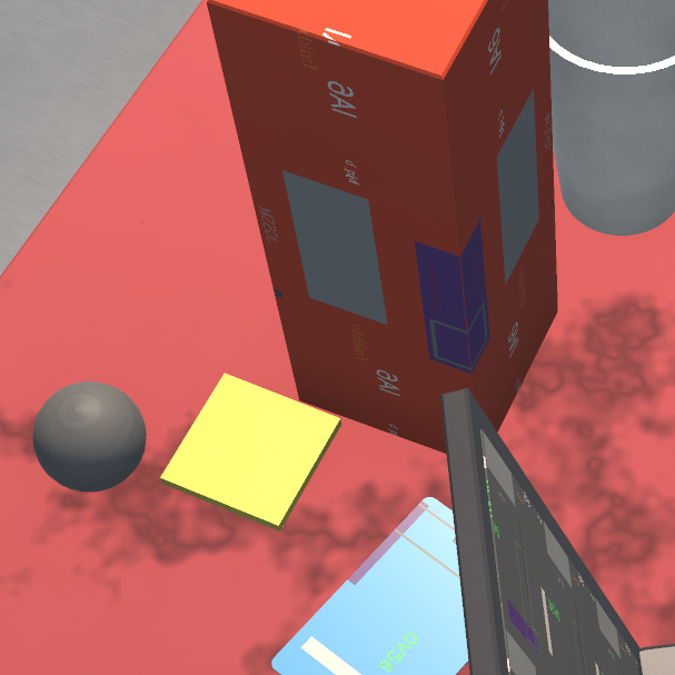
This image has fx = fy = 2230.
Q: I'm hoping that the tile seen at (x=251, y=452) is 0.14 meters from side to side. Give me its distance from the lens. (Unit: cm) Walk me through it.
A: Real span ≈ 4.9 cm
Endpoints: (192, 427), (311, 475)
Span in the image = sqrt((311 - 192)^2 + (475 - 427)^2) = 128 px
Distance from the camera = focal length * real span / span in the image = 2230 * 4.9 / 128 = 85.4 cm
